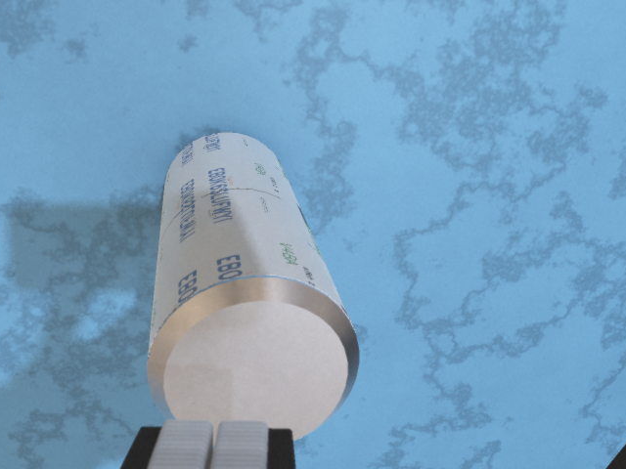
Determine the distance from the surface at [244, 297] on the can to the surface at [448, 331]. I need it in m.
Looks like 0.208 m.
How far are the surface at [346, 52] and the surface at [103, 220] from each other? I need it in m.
Around 0.127 m.
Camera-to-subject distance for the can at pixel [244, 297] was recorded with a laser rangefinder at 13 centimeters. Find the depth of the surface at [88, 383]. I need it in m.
That's 0.28 m.
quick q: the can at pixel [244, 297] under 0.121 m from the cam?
No
